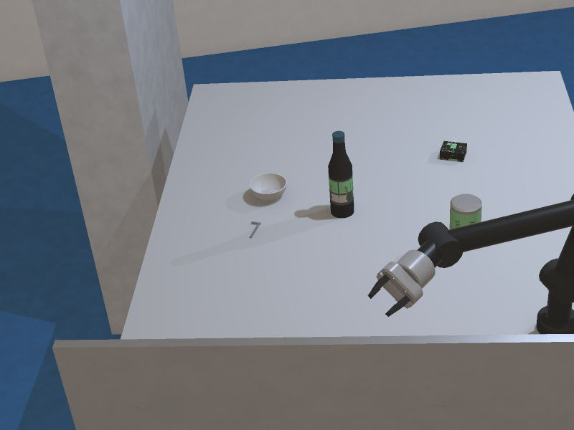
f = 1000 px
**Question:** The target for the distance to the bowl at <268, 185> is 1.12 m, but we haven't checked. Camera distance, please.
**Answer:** 2.66 m

